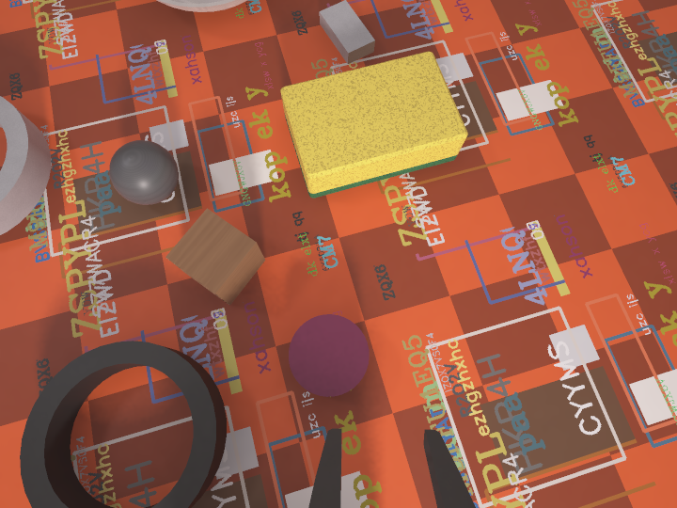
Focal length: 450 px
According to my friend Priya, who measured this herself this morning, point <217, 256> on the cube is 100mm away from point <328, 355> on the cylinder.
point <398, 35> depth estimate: 414mm
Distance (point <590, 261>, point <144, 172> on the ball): 342mm
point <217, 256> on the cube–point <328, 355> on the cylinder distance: 100mm
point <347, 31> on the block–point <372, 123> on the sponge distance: 113mm
